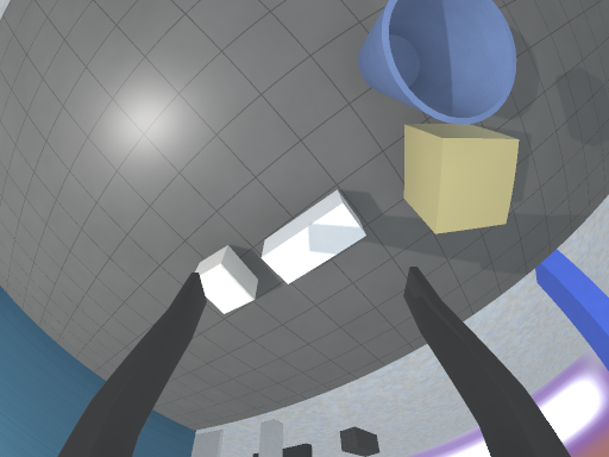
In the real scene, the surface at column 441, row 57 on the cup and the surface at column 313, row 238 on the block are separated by 157 mm, point to point.
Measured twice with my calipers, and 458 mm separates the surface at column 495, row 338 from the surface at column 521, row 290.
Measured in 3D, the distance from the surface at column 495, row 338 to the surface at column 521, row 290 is 458 mm.
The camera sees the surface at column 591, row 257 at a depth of 1298 mm.
